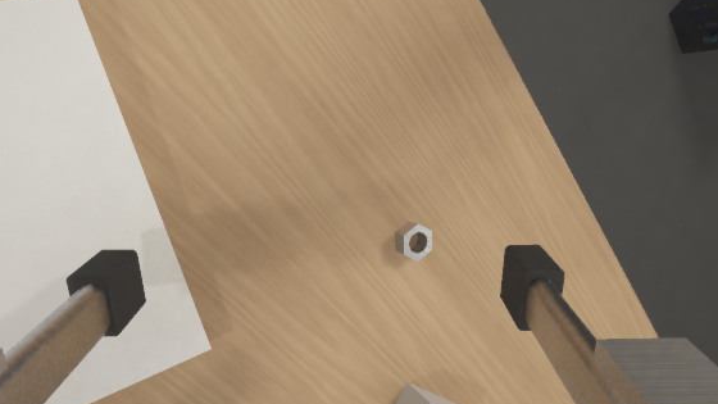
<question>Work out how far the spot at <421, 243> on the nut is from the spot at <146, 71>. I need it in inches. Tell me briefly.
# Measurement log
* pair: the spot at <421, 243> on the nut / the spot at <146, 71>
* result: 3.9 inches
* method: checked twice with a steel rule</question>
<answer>The spot at <421, 243> on the nut and the spot at <146, 71> are 3.9 inches apart.</answer>
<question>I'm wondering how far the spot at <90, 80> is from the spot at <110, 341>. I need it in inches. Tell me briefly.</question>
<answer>Measured in 3D, the distance from the spot at <110, 341> to the spot at <90, 80> is 2.5 inches.</answer>
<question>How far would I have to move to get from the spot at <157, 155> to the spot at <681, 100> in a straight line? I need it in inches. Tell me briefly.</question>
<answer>Measured in 3D, the distance from the spot at <157, 155> to the spot at <681, 100> is 61.9 inches.</answer>
